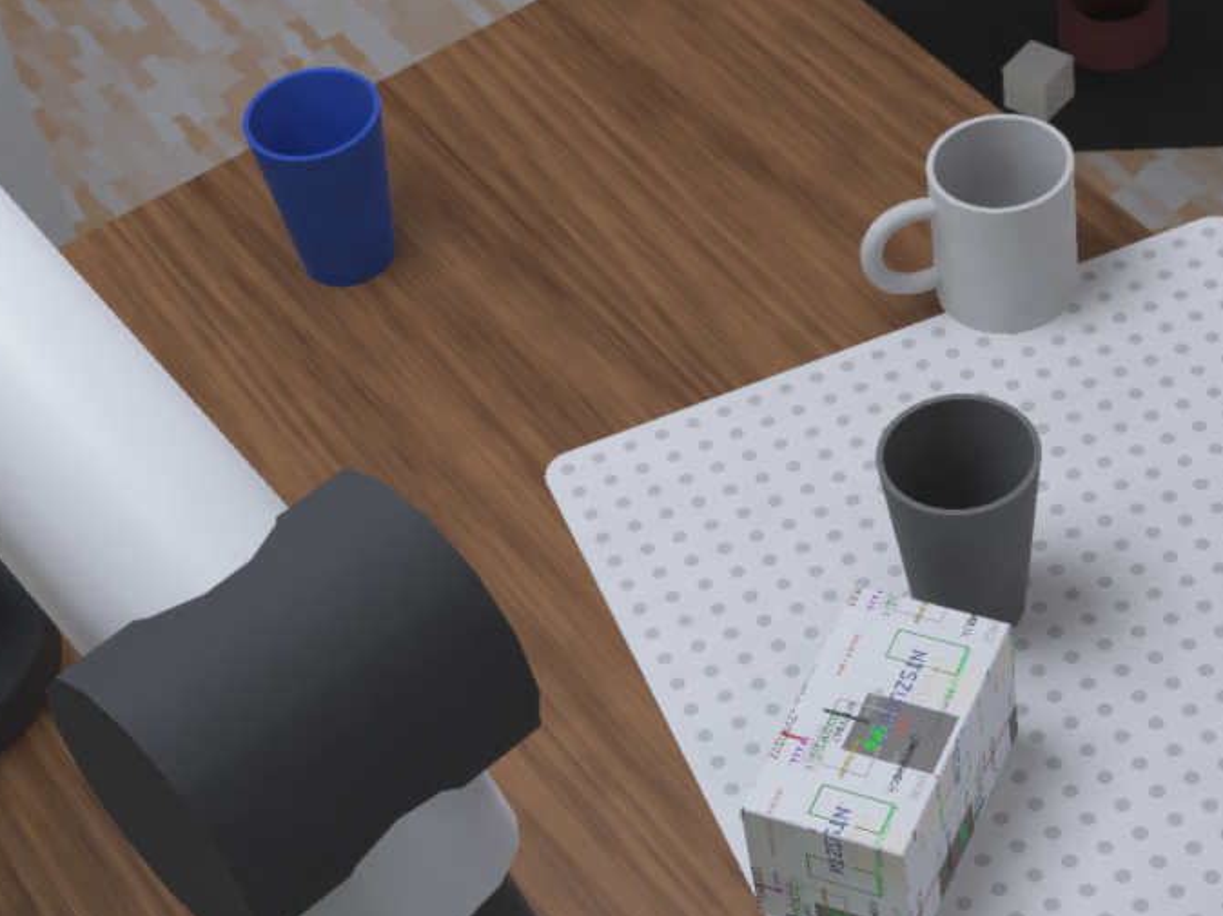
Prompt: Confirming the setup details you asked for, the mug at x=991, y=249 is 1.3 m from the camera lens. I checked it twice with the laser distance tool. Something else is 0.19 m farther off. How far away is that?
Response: 1.49 m

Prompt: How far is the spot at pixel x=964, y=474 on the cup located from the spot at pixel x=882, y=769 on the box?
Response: about 0.16 m

